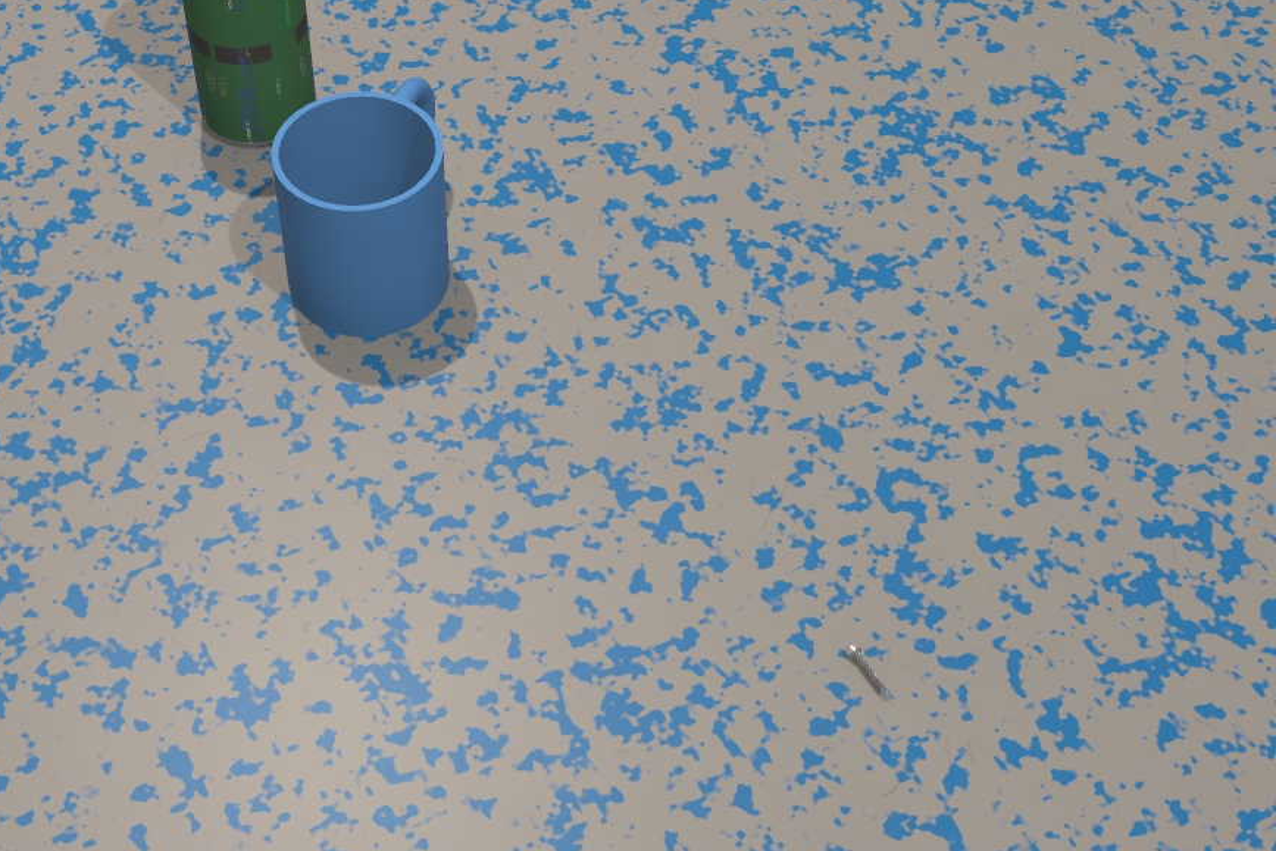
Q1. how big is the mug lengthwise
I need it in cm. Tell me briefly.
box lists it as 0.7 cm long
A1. It looks closer to 10.1 cm, so I'd double-check that 0.7 cm.

